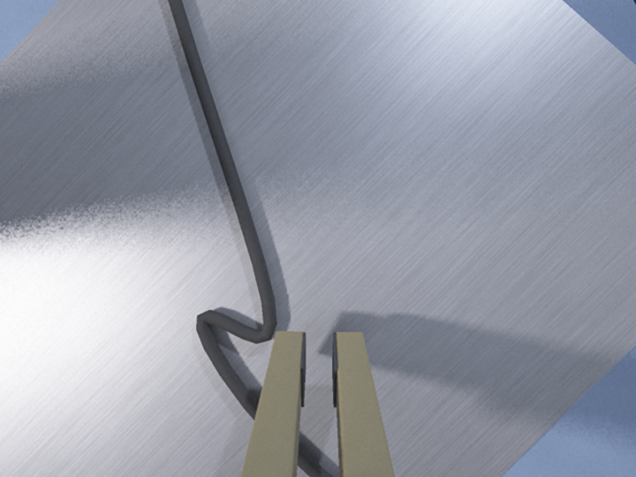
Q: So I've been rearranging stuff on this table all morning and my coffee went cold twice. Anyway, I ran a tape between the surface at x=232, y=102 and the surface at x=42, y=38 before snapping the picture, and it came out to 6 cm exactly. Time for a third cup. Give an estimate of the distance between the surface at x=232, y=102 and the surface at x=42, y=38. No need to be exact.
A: 6 cm
